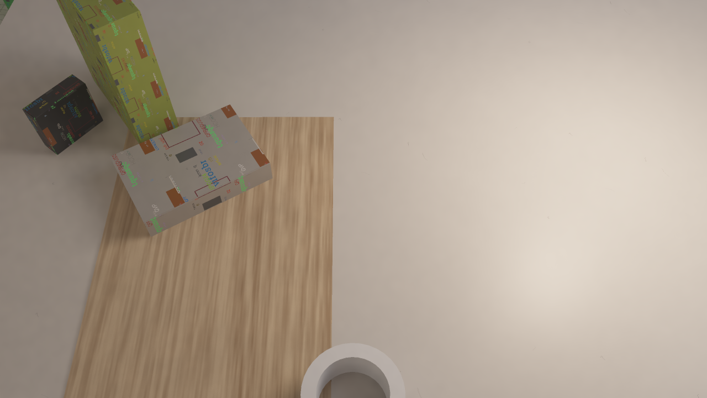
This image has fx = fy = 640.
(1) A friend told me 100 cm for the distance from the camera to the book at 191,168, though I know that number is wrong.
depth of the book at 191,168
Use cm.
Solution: Roughly 82 cm from the viewpoint.
